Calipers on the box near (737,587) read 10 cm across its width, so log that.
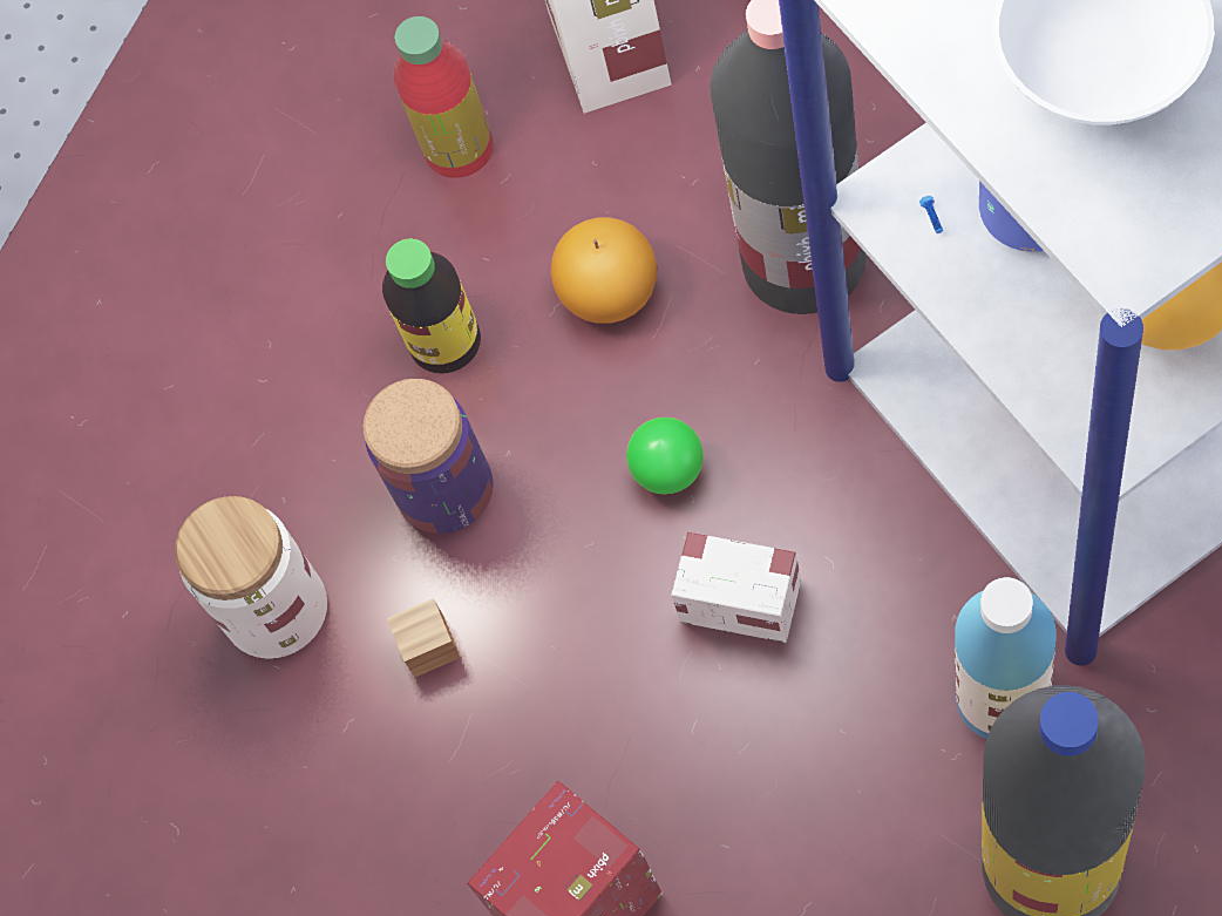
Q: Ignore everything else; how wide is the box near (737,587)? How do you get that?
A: Actual size ~ 10.0 cm (as stated)
So the width is 10.0 cm.
